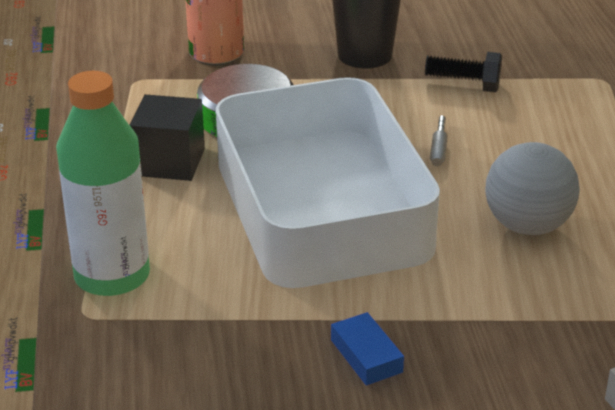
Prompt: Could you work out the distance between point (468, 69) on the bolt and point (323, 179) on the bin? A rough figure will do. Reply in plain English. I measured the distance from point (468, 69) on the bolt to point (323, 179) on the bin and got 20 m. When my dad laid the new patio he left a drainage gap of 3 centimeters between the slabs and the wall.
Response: That 20 m doesn't fit this picture. I'd estimate 20 centimeters.

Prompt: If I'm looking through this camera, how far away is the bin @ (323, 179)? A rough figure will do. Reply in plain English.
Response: About 108 centimeters.

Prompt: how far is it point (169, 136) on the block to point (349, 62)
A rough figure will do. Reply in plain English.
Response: It's about 24 centimeters.

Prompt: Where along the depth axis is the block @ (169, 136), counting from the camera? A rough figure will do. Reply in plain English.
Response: Approximately 106 centimeters.

